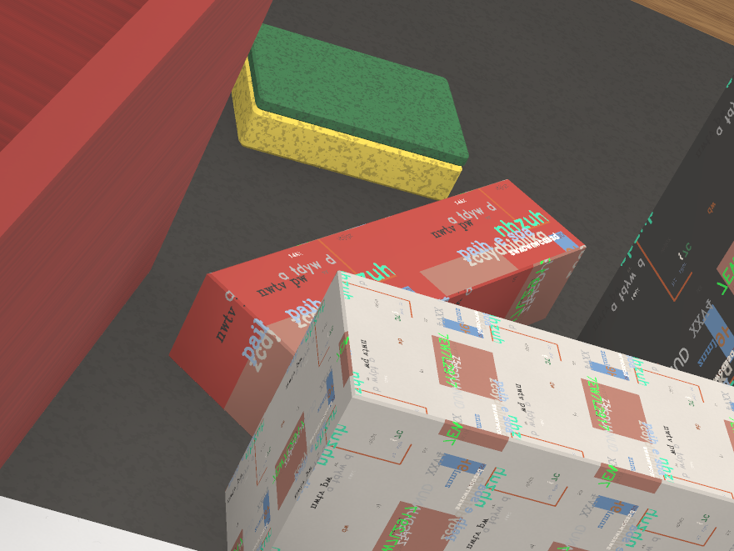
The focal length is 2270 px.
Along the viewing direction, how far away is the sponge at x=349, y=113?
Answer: Roughly 918 millimeters.
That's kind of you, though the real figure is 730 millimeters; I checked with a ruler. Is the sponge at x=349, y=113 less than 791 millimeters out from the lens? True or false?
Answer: True.
